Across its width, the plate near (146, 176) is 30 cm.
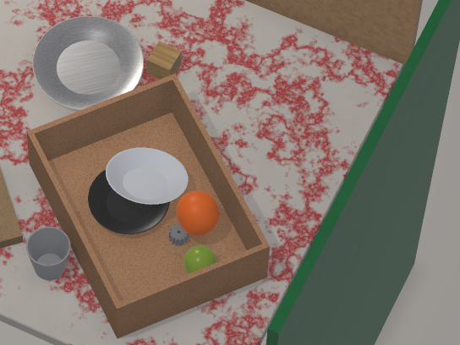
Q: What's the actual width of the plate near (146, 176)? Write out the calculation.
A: Real span: about 30.0 cm (your figure)
Answer: 30.0 cm
